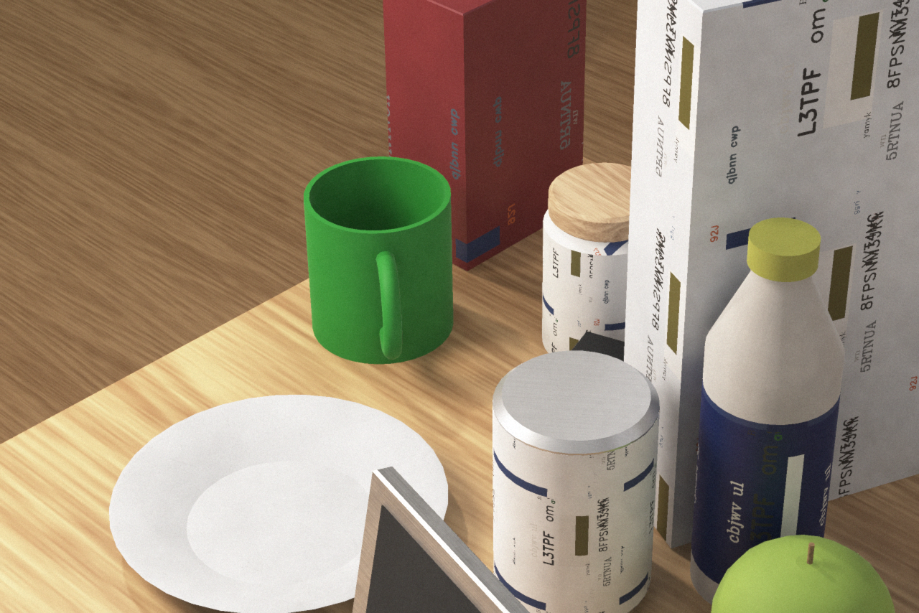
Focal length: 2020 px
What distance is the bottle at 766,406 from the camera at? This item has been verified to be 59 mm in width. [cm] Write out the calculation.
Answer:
True size = 5.9 cm (given)
Opposite edges: (701, 407), (837, 417)
Apparent size = √((837 - 701)² + (417 - 407)²) = 136 px
Distance from the camera = focal length · true size / apparent size = 2020 · 5.9 / 136 = 87.6 cm
